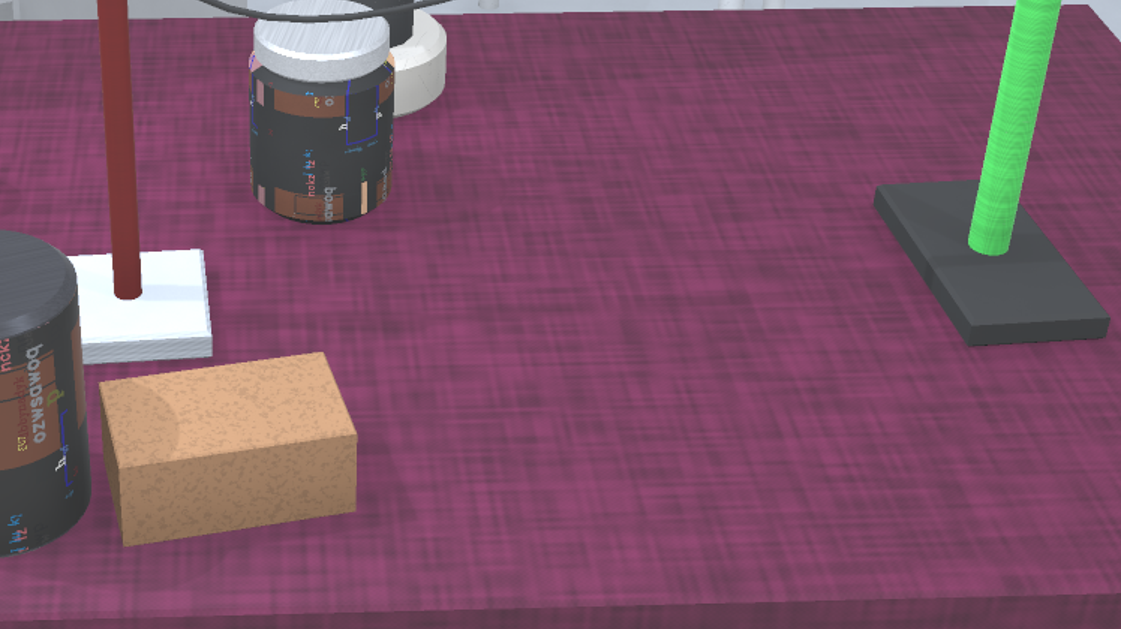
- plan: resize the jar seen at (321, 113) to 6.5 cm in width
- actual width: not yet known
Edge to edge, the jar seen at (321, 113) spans 7 cm.
